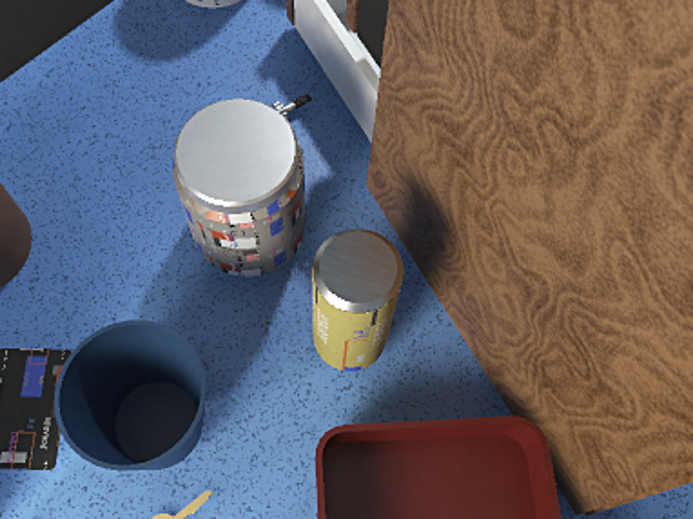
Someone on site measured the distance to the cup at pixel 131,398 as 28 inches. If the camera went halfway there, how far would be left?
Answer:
14 inches
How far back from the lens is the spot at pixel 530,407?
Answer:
Approximately 26.5 inches
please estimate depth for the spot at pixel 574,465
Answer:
Approximately 25.4 inches
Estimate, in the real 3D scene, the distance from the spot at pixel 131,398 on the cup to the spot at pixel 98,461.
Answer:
Approximately 5.3 inches
